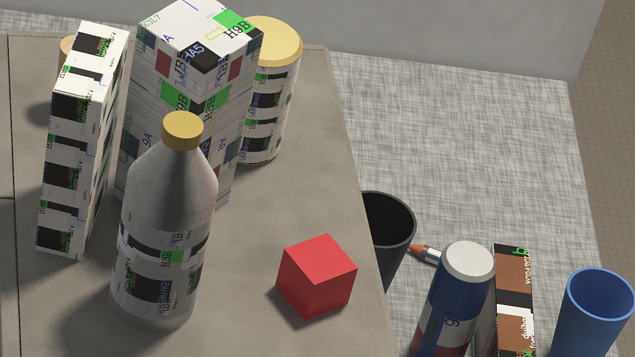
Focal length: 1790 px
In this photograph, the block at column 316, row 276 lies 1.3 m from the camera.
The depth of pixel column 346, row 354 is 1.3 m.
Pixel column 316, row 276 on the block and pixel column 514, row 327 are 0.3 m apart.
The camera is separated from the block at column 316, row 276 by 1.3 m.
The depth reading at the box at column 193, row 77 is 1.3 m.
